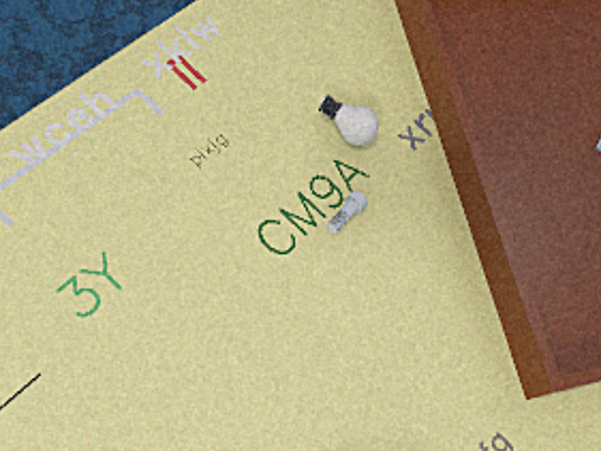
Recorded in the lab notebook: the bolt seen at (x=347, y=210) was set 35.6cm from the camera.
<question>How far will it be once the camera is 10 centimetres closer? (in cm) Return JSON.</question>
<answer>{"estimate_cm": 25.6}</answer>
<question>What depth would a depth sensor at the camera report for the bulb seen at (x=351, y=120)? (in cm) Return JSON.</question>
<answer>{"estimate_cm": 37}</answer>
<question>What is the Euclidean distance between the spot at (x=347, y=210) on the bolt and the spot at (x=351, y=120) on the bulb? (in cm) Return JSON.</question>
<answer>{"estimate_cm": 5.3}</answer>
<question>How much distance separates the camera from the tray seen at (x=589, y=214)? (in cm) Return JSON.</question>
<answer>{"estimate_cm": 39.6}</answer>
